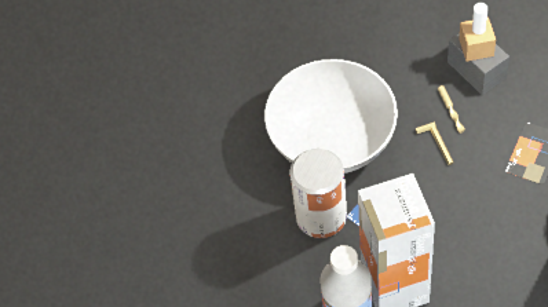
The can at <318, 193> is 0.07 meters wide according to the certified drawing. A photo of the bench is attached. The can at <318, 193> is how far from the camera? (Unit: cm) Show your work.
Actual span = 7.0 cm (from the question)
Edge pixels: (293, 195), (344, 191)
Span in pixels = √((344 − 293)² + (195 − 191)²) = 51 px
Focal length ≈ 1190 px
Distance = focal length × actual span ÷ span in pixels = 1190 × 7.0 ÷ 51 = 163.3 cm
